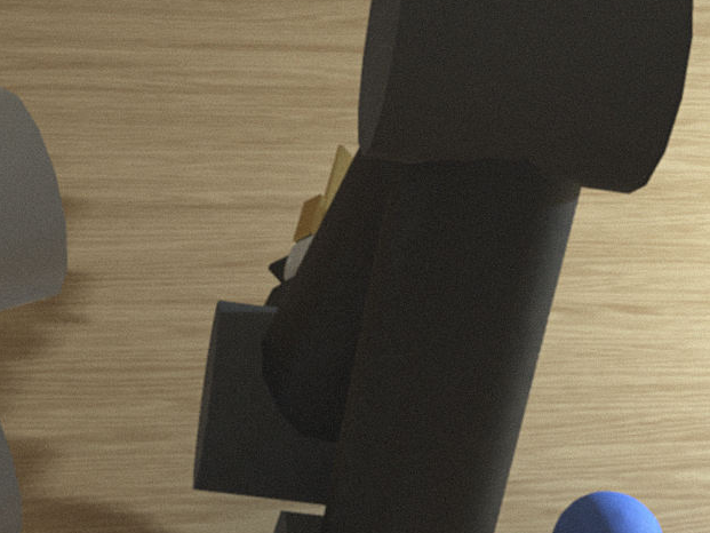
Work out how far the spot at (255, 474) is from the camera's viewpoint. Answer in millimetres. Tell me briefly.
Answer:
887 mm or so.
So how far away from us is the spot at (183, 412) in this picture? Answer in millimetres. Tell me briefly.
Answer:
About 1045 mm from the camera.
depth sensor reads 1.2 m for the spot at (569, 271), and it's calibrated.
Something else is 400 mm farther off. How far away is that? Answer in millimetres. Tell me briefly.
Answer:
Going by the figure you gave, it's 1600 mm.
